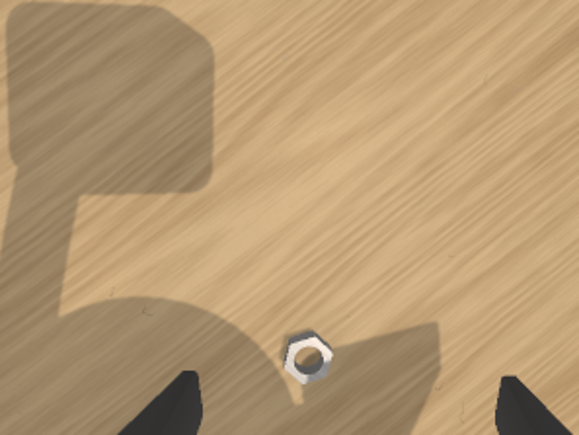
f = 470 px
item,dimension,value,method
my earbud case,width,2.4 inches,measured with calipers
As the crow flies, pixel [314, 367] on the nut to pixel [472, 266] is 2.3 inches.
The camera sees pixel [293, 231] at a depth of 5.5 inches.
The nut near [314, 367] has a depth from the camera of 5.5 inches.
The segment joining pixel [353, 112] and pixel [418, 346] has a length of 3 inches.
